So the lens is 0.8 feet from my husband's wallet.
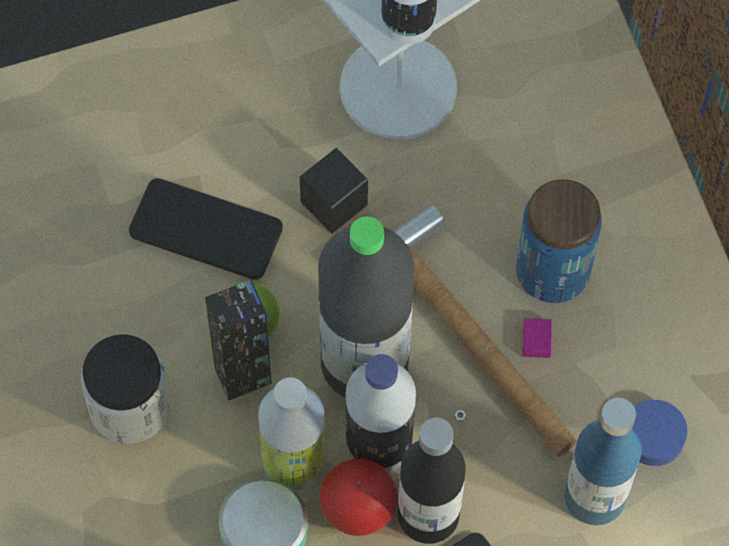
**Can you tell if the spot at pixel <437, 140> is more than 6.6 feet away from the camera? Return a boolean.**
true

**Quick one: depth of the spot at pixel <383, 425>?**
7.5 feet.

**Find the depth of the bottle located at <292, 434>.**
Looks like 7.5 feet.

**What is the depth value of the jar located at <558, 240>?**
Maybe 7.8 feet.

